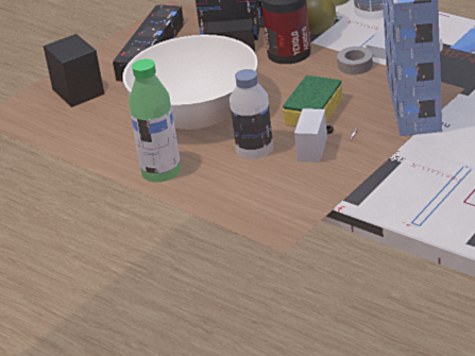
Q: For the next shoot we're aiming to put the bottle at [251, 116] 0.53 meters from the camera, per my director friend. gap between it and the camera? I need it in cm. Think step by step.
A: Physical span ≈ 5.0 cm
Endpoints: (232, 116), (269, 111)
Span in pixels = sqrt((269 - 232)^2 + (116 - 111)^2) = 37 px
Focal length ≈ 1200 px
Depth = focal length * physical span / span in pixels = 1200 * 5.0 / 37 = 162.2 cm
